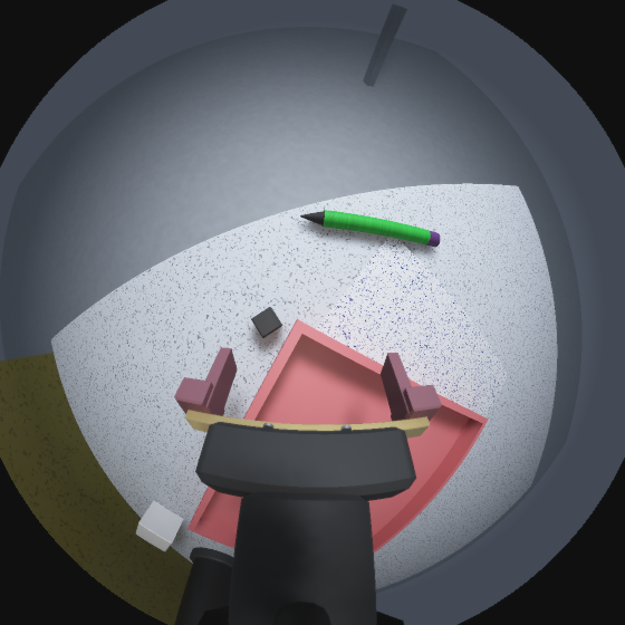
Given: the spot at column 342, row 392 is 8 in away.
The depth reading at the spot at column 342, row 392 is 8 in.
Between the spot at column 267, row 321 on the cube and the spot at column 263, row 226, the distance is 4 in.
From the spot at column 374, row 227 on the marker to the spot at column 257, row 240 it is 5 in.
